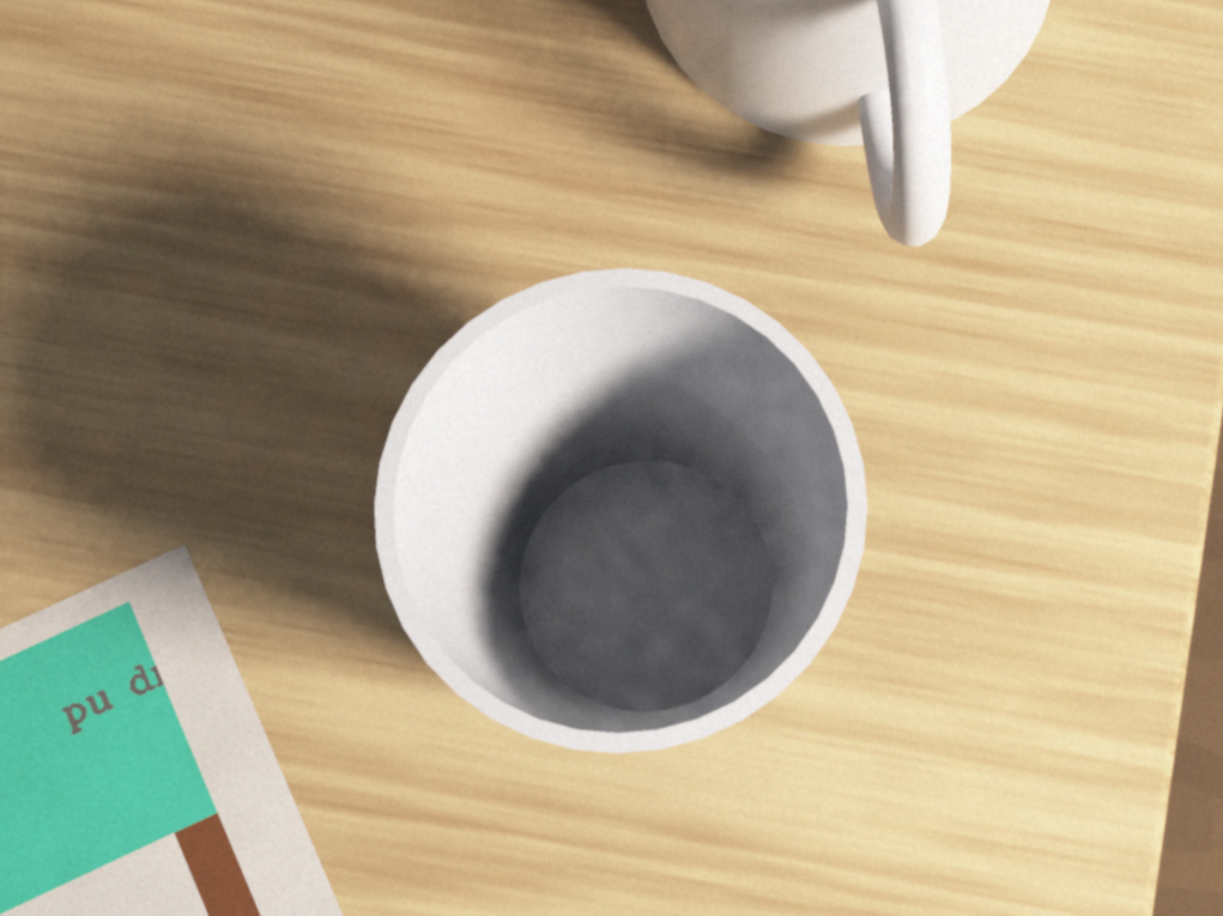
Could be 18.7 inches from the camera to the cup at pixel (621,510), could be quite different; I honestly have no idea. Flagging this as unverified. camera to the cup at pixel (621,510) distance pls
18.1 inches
